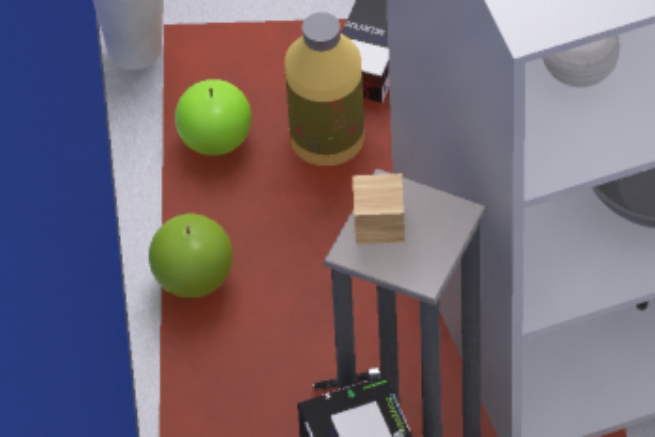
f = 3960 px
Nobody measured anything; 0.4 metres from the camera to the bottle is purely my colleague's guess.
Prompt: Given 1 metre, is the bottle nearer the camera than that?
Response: no

